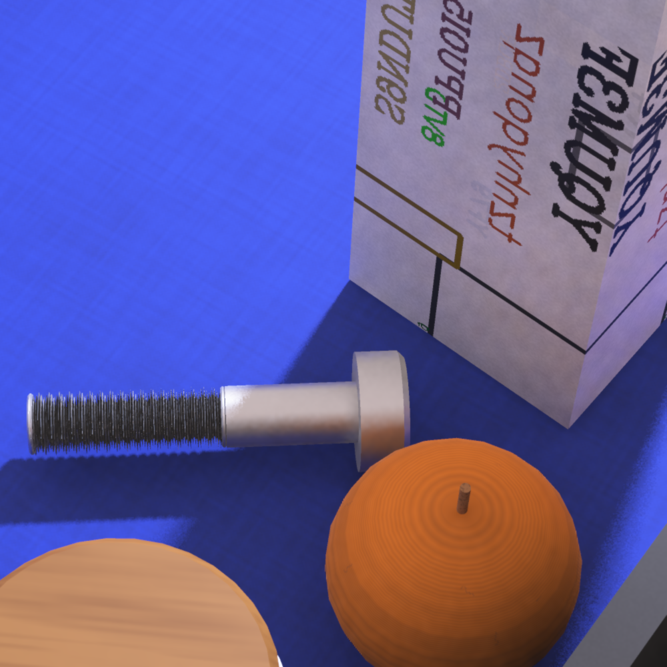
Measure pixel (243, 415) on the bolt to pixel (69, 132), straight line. About 118mm.
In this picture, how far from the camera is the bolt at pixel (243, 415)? About 576mm.
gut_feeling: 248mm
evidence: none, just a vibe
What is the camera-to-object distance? About 576mm.
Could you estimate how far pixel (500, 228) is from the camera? About 557mm.
